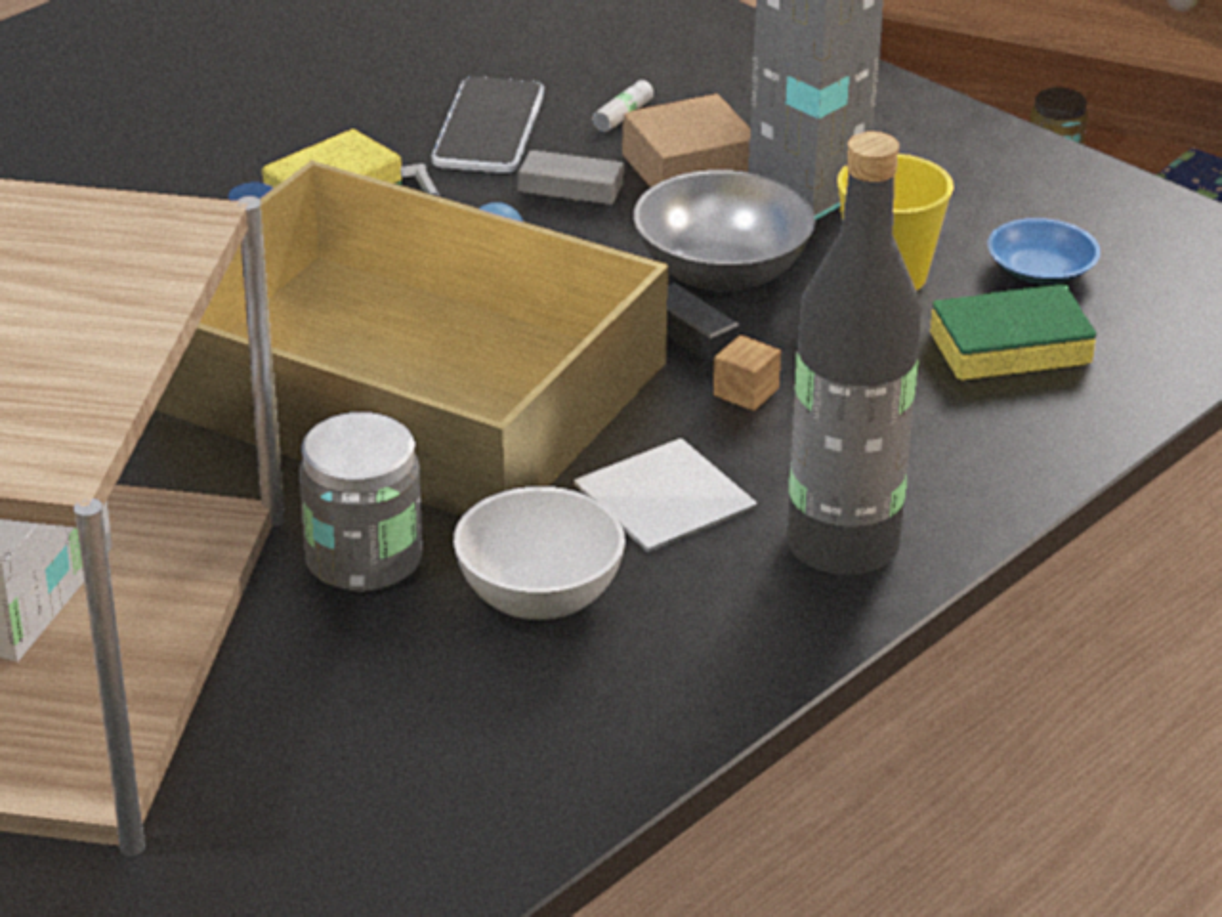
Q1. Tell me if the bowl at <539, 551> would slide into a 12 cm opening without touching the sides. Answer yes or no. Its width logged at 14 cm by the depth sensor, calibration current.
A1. no

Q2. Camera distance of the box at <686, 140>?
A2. roughly 285 cm

